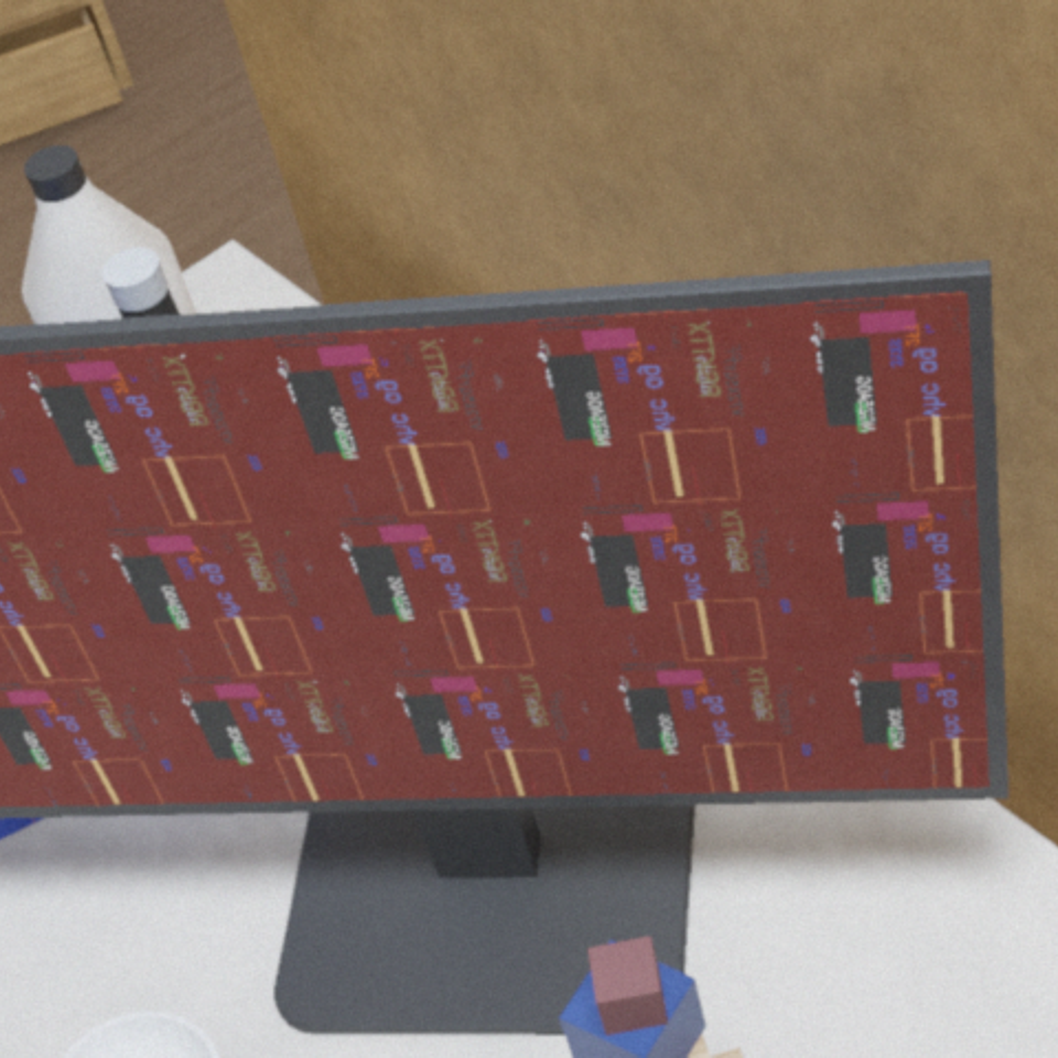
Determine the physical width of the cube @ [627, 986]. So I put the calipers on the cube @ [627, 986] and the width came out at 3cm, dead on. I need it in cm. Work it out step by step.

Physical span = 3.0 cm (your figure)
Answer: 3.0 cm
